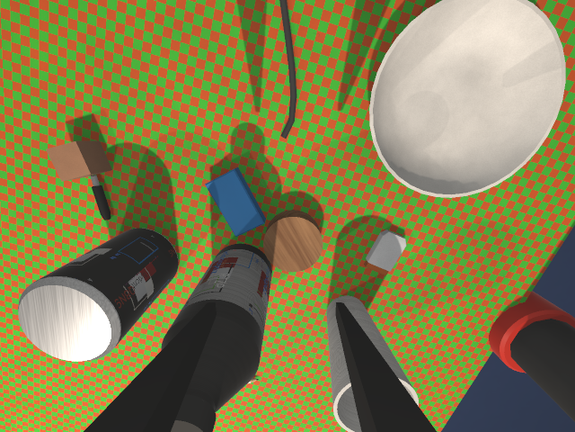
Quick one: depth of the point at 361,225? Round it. The point at 361,225 sits 27 cm from the camera.
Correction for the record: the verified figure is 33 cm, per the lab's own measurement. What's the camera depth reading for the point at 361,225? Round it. The distance from the camera to the point at 361,225 is 33 cm.
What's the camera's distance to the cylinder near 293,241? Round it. Seen from the camera, the cylinder near 293,241 lies at a depth of 30 cm.
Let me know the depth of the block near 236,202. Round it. The camera depth at the block near 236,202 is 30 cm.
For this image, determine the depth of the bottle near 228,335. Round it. The bottle near 228,335 has a depth from the camera of 20 cm.
